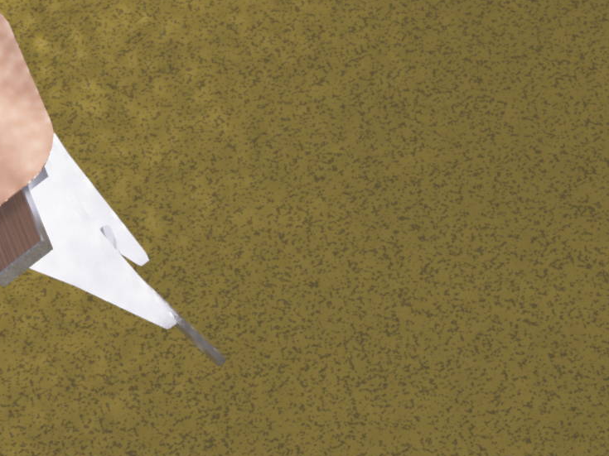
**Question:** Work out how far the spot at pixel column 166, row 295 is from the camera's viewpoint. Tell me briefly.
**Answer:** 40.7 inches.

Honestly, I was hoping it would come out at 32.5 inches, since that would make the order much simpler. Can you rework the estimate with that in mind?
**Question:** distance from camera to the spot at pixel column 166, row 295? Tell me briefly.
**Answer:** I'd say 40.7 inches.

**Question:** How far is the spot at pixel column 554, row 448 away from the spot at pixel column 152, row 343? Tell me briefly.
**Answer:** ~6.8 inches

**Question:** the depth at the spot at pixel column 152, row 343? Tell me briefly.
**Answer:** Estimated at 40.1 inches.

